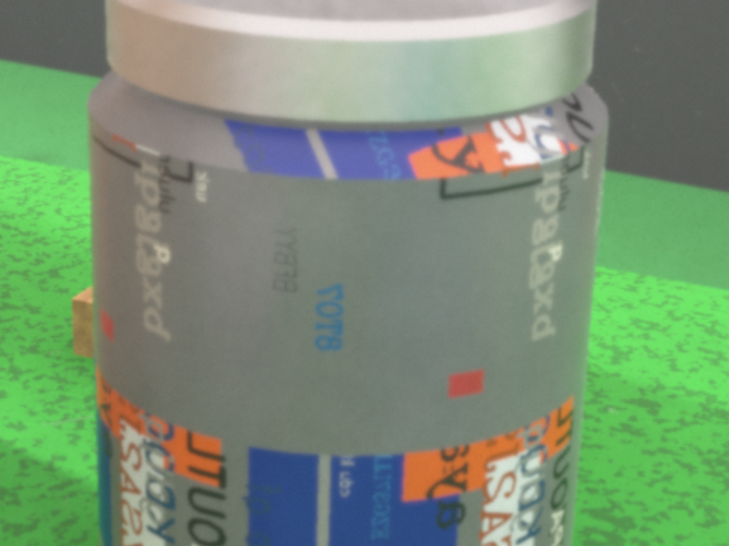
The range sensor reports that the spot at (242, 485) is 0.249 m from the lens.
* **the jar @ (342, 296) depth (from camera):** 0.236 m
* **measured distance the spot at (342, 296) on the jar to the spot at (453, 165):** 0.023 m
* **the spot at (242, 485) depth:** 0.249 m
